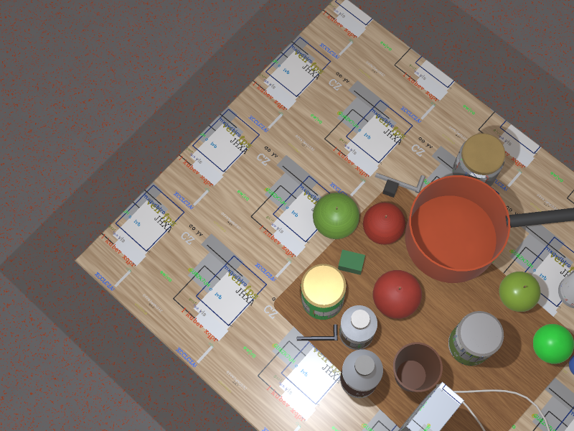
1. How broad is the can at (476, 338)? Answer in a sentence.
The physical width of the can at (476, 338) comes out to 0.2 ft.
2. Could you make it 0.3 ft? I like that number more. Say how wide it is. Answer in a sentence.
Width-wise, the can at (476, 338) comes in at 0.2 ft.
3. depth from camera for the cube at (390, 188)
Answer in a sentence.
The cube at (390, 188) has a depth from the camera of 5.2 ft.
